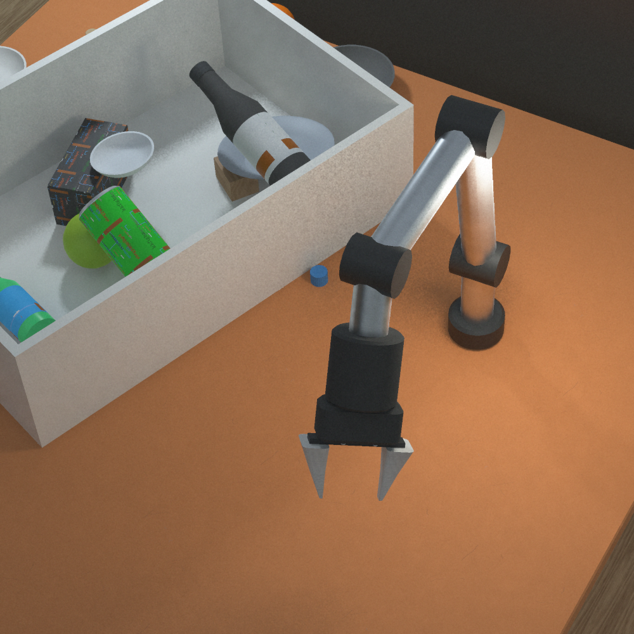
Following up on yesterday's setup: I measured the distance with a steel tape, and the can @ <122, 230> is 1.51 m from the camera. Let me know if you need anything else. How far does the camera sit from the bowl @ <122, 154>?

1.62 m

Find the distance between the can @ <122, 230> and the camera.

1.51 m

